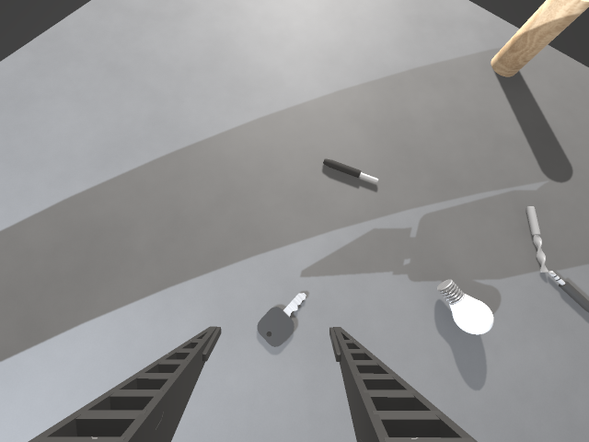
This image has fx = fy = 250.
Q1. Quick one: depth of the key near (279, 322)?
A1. The key near (279, 322) sits about 0.193m away.

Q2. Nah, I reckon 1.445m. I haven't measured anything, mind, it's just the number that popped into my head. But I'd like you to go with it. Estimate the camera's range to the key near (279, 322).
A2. Looks like 0.193m.

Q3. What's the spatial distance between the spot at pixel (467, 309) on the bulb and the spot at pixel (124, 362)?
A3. The distance is about 0.255m.

